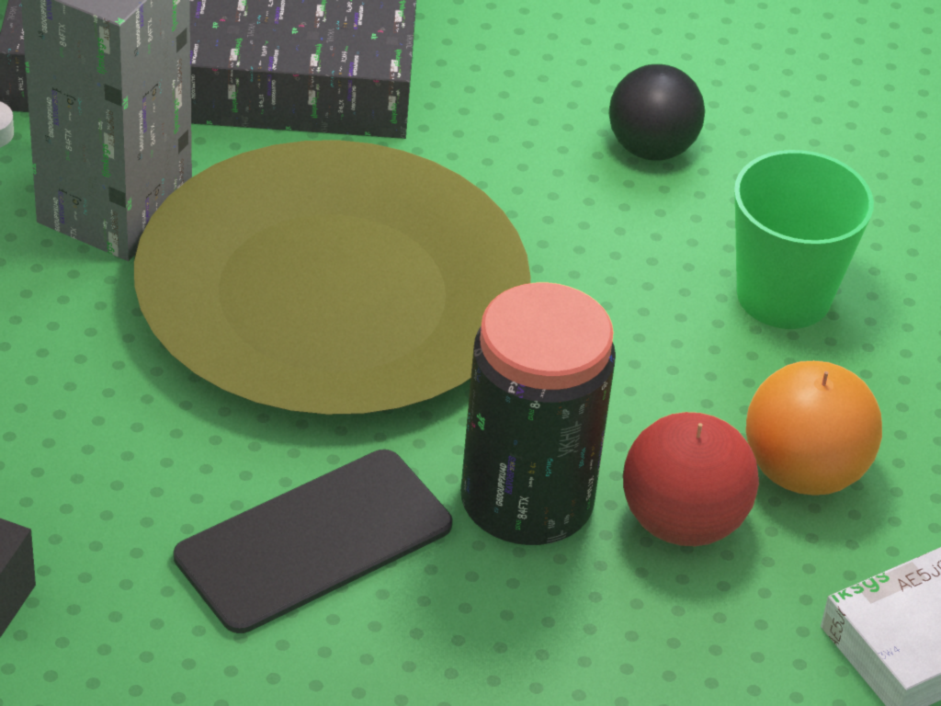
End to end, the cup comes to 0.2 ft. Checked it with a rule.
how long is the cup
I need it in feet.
0.2
